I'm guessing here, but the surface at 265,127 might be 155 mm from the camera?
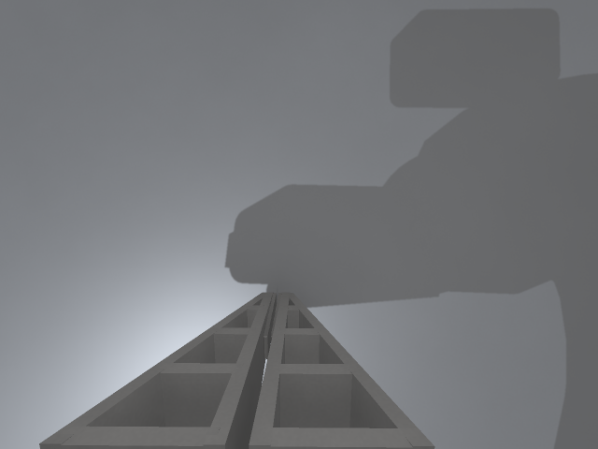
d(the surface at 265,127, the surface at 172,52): 58 mm
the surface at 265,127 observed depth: 134 mm
